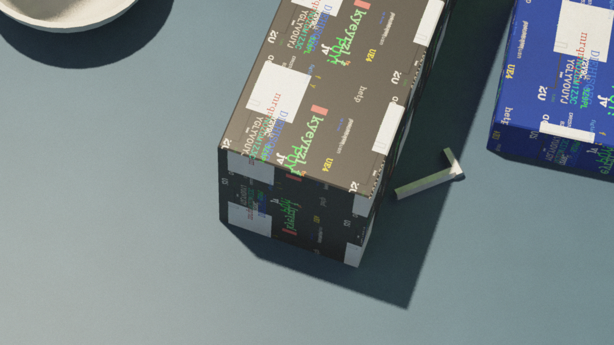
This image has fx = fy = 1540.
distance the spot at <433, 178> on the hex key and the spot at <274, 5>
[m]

about 0.125 m

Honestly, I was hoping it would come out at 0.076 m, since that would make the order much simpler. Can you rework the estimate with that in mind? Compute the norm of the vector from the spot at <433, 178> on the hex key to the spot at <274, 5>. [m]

about 0.125 m

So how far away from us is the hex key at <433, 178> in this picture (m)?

about 0.733 m

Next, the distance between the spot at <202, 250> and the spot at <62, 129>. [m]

about 0.093 m

